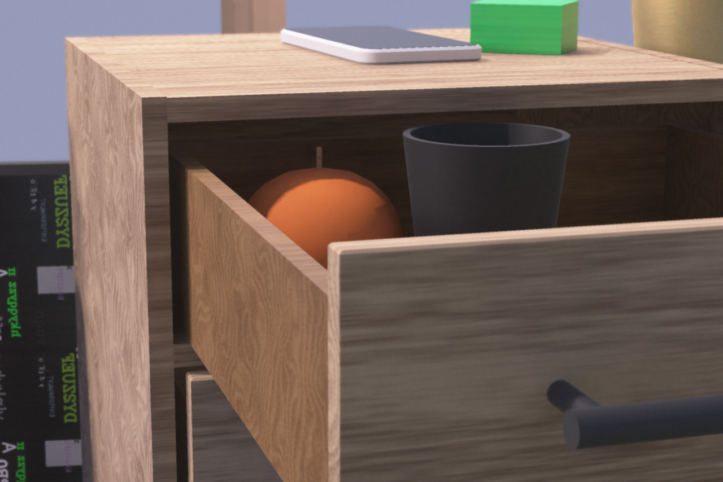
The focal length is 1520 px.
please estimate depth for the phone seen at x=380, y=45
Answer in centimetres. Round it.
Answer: 78 centimeters.
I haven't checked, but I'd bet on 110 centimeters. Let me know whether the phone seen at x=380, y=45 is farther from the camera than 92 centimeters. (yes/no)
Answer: No.
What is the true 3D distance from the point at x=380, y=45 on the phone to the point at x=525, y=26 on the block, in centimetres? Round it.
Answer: 9 centimeters.
